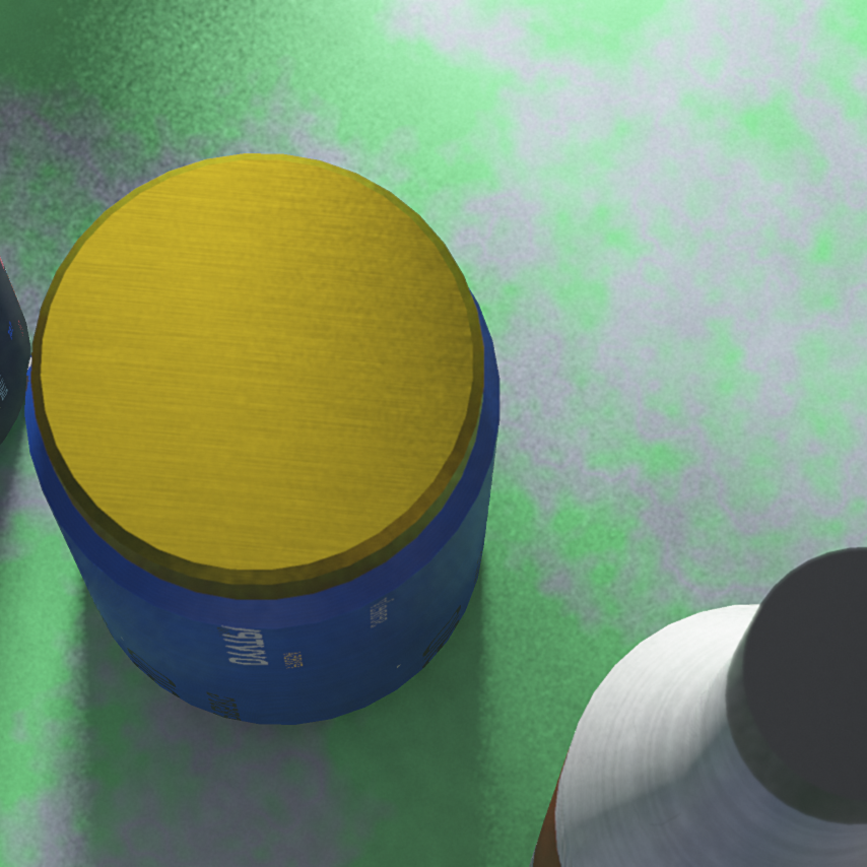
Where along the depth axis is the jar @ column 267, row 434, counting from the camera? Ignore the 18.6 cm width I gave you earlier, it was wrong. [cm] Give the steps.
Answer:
Actual size ≈ 8.0 cm
Edge pixels: (62, 534), (490, 335)
Size in pixels = √((490 − 62)² + (534 − 335)²) = 472 px
Focal length ≈ 2700 px
Distance = focal length × actual size ÷ size in pixels = 2700 × 8.0 ÷ 472 = 45.8 cm
